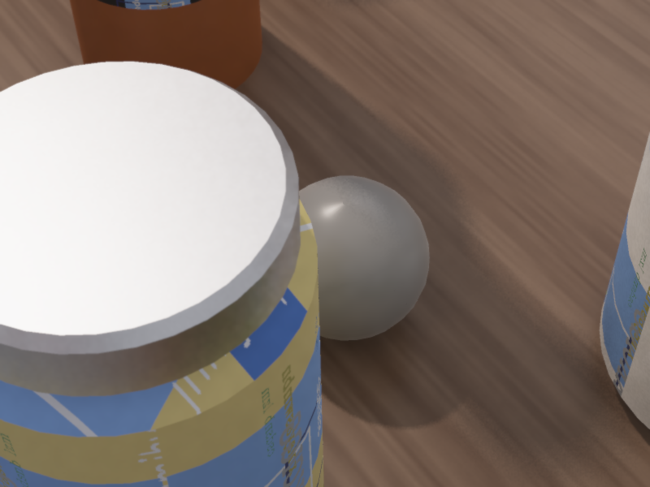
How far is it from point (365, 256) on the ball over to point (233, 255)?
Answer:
Around 0.111m, point to point.
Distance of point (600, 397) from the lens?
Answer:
0.305m, roughly.
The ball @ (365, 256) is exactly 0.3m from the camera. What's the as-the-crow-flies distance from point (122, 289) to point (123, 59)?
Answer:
0.211m
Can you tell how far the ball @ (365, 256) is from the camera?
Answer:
0.3m from the camera.
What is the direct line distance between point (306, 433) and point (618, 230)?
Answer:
I get 0.161m.
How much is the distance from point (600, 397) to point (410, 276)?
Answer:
It comes to 0.062m.
